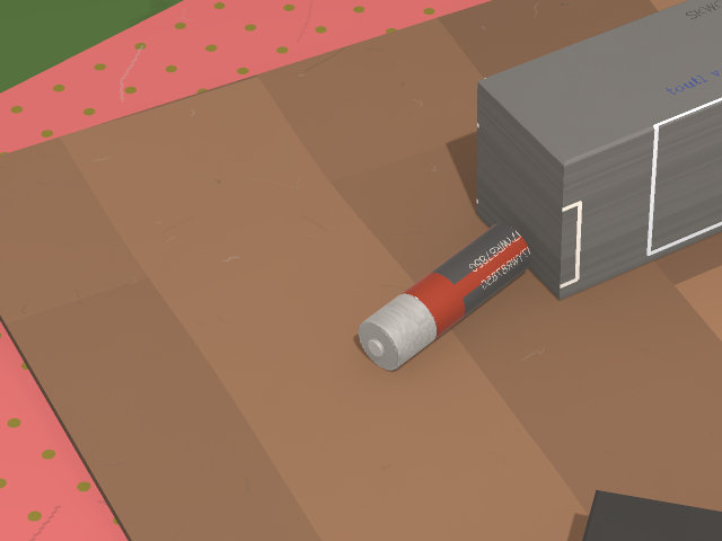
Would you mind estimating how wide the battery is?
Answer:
1.4cm
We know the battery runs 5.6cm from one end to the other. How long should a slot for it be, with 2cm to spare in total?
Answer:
7.6cm
